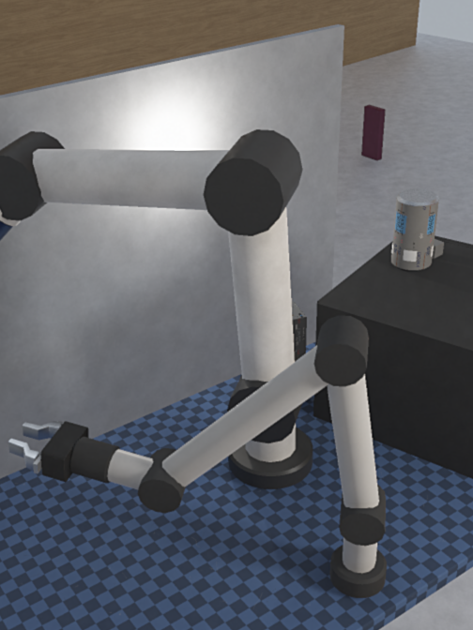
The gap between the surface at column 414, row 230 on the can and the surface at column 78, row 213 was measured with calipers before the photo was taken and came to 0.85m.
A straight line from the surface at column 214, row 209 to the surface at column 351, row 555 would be 0.63m long.
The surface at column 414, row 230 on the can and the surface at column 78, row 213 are 0.85m apart.
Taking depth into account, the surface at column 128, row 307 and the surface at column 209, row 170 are 0.96m apart.
